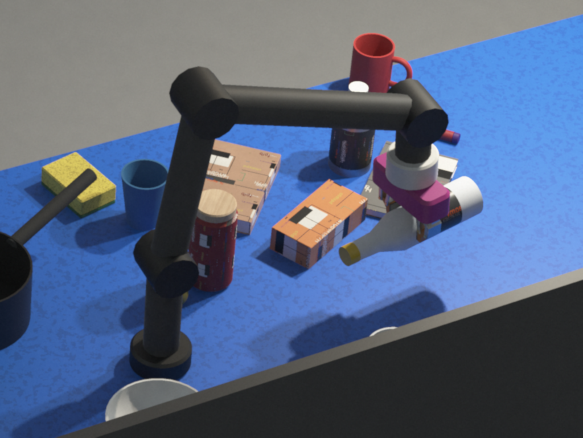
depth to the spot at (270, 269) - 3.53 m
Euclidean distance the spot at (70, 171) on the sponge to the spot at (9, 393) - 0.46 m
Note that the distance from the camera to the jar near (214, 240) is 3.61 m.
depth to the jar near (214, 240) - 3.61 m
